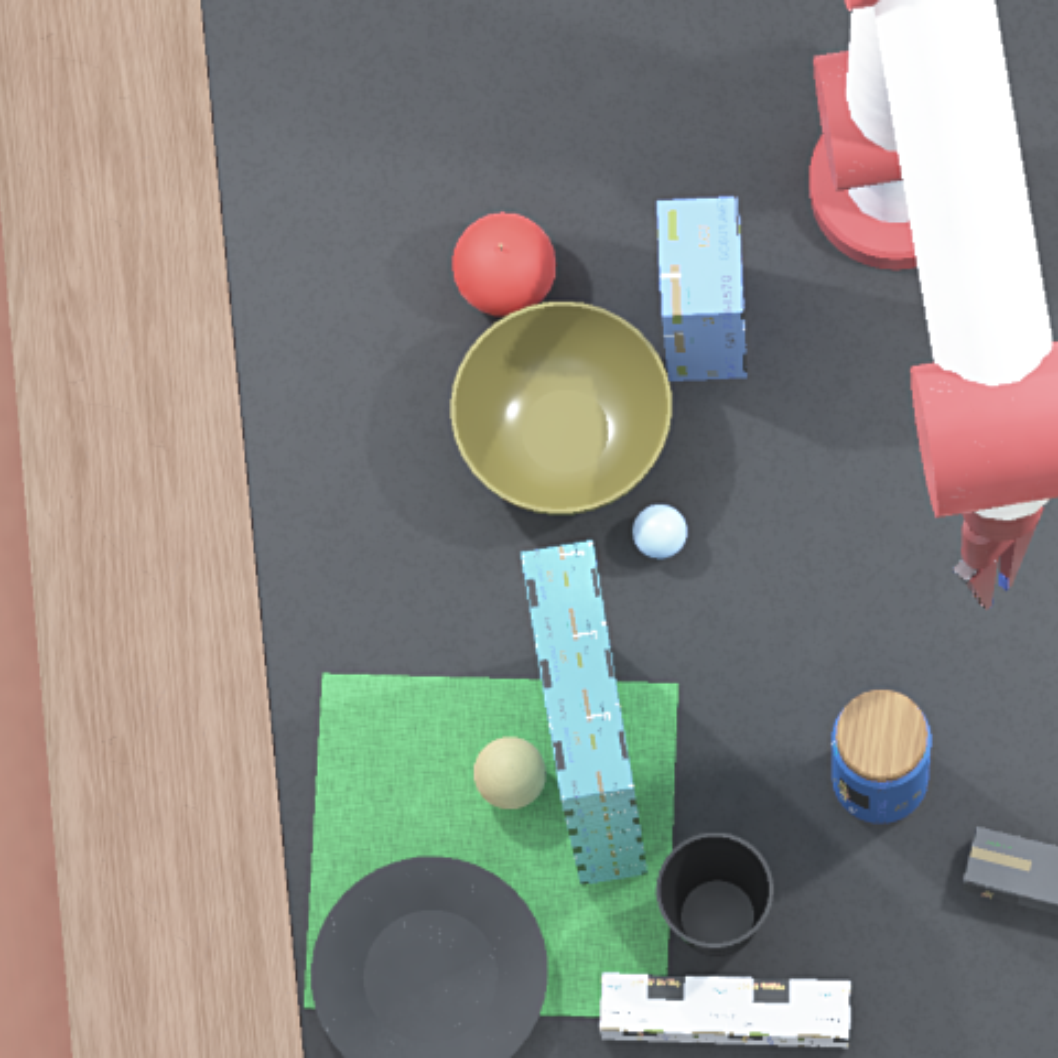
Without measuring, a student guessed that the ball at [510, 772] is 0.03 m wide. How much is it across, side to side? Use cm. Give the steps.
Distance ≈ 411.1 cm
Edge pixels: (485, 798), (535, 748)
Apparent span = √((535 − 485)² + (798 − 748)²) = 71 px
Focal length ≈ 5270 px
Physical span = distance × apparent span / focal length = 411.1 × 71 / 5270 = 5.5 cm
